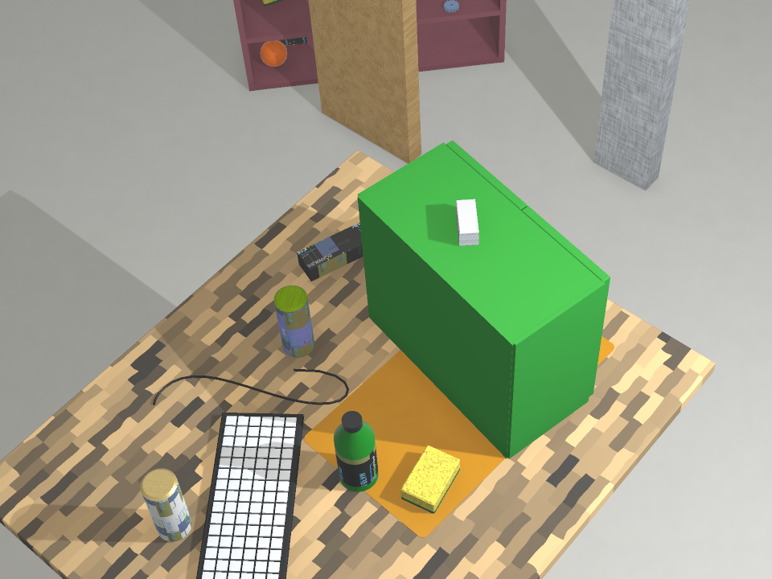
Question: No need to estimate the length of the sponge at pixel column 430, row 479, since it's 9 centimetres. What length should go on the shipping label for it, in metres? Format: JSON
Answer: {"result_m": 0.09}

